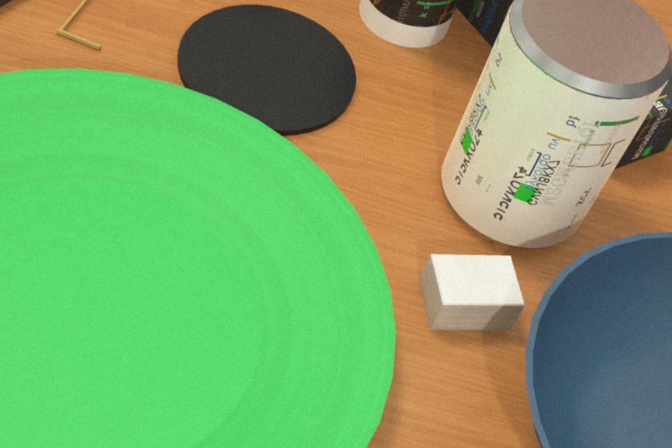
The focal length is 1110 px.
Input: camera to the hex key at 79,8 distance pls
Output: 57.7 cm.
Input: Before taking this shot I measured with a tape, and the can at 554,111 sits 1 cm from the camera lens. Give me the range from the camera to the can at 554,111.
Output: I think there's been a mix-up: it looks like 47 cm, not 1 cm.
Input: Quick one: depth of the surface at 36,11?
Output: 57.2 cm.
